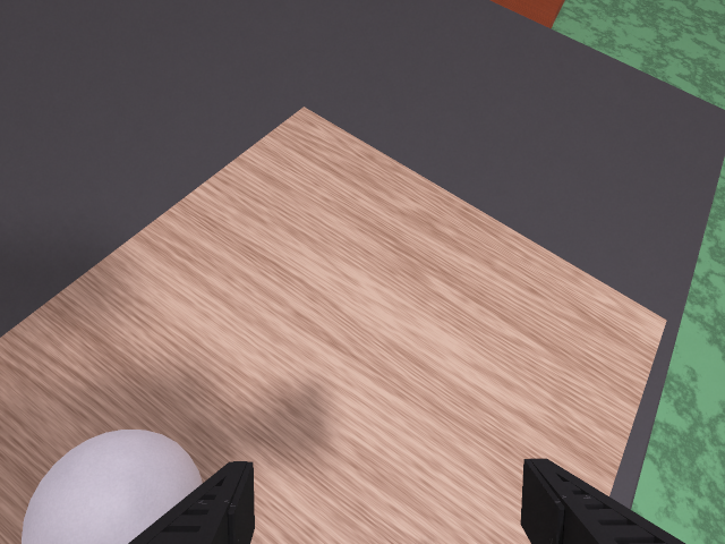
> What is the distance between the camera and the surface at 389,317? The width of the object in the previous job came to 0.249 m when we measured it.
0.26 m.
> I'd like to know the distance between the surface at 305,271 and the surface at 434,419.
0.105 m.
